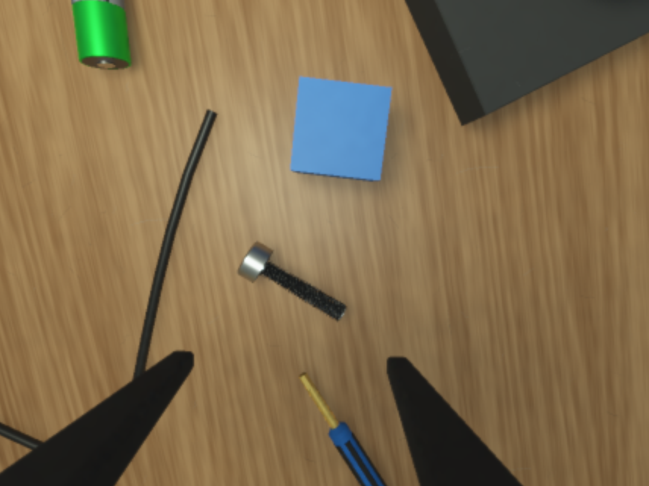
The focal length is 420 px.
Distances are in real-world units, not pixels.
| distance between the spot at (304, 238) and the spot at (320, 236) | 10 mm. |
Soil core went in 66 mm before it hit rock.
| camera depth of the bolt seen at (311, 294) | 251 mm. |
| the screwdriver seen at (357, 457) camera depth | 265 mm. |
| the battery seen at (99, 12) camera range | 221 mm. |
